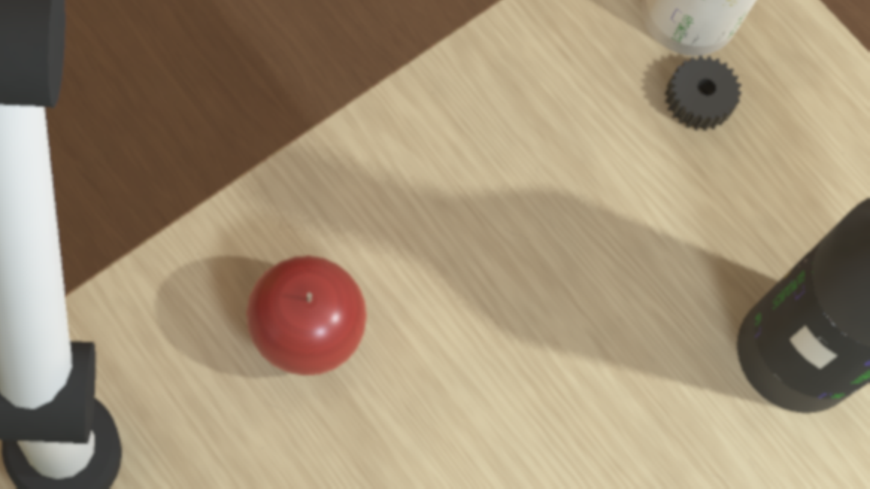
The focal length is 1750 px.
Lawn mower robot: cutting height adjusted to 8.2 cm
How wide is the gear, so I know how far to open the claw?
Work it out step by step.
Depth ≈ 110.7 cm
Endpoints: (672, 78), (735, 109)
Span in pixels = √((735 - 672)² + (109 - 78)²) = 70 px
True span = depth × span in pixels / focal length = 110.7 × 70 / 1750 = 4.4 cm
